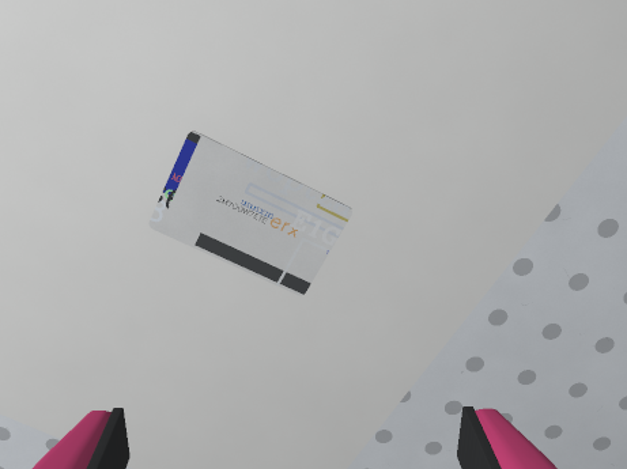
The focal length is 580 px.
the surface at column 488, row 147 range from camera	27.1cm.
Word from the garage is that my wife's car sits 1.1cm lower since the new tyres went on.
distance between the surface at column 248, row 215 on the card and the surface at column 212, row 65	7.1cm.
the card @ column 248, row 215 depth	28cm.
